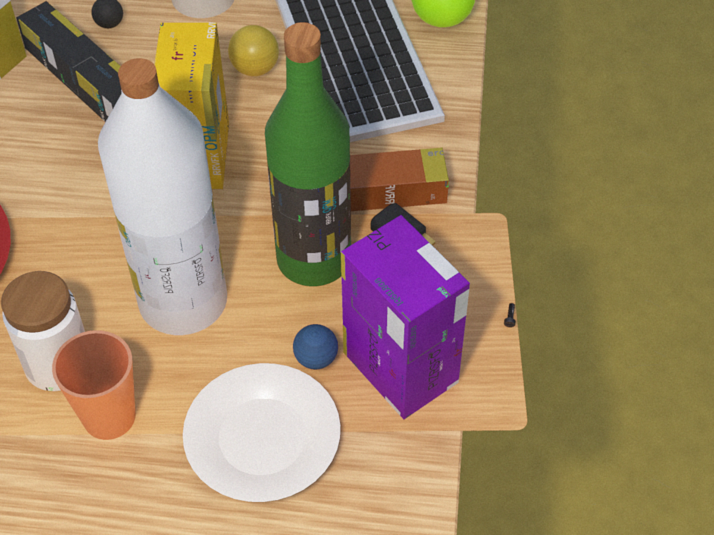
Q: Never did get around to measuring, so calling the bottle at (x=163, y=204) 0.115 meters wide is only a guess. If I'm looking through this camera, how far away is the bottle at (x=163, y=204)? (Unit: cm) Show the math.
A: Physical span ≈ 8.6 cm
Edge pixels: (113, 208), (210, 184)
Apparent span = √((210 − 113)² + (208 − 184)²) = 100 px
Focal length ≈ 1270 px
Depth = focal length × physical span ÷ apparent span = 1270 × 8.6 ÷ 100 = 109.2 cm
